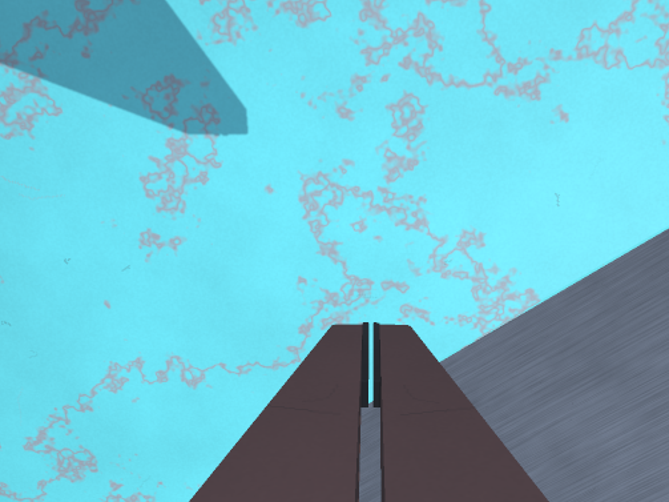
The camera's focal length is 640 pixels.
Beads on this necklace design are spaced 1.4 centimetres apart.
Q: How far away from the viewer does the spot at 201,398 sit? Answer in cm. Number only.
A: 19
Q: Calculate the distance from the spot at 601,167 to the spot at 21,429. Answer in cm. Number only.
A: 19
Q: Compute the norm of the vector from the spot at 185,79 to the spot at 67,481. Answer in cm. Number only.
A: 14
